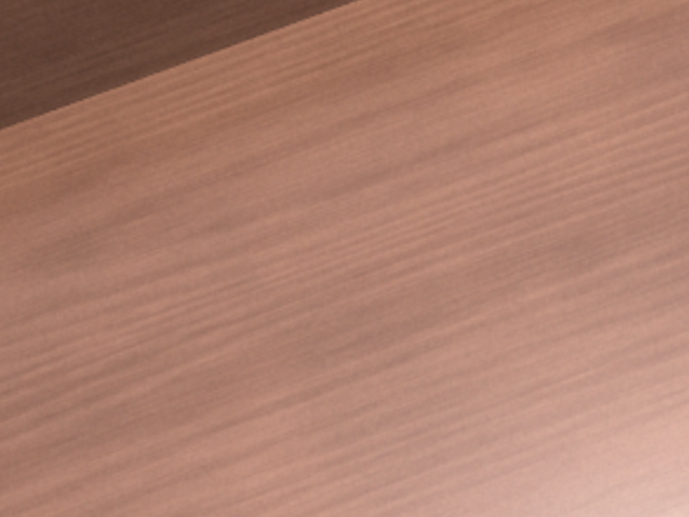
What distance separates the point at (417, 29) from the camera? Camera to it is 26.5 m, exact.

Roughly 26.5 centimetres. The 26.5 m figure must have the wrong number or unit.

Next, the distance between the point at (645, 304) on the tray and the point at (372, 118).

6.6 centimetres

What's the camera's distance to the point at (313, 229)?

25.4 centimetres

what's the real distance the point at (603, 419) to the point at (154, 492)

8.2 centimetres

